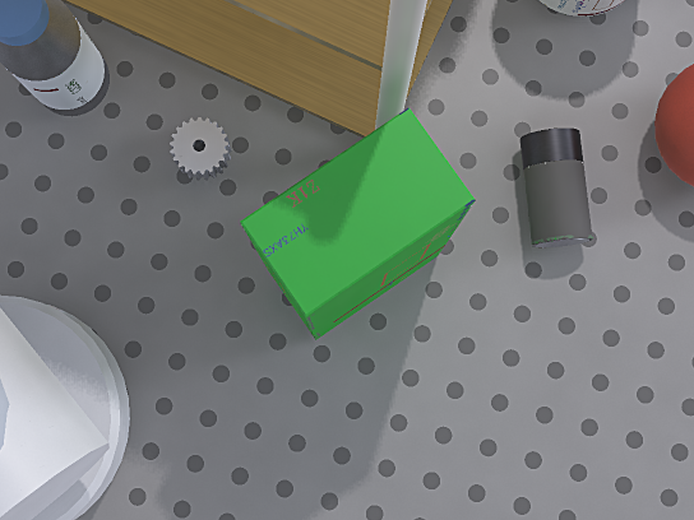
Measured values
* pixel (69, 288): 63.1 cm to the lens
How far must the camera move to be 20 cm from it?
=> It works out to 43.1 cm.
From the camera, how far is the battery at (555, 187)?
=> The battery at (555, 187) has a depth from the camera of 60.6 cm.
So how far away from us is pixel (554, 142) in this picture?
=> The depth of pixel (554, 142) is 60.9 cm.
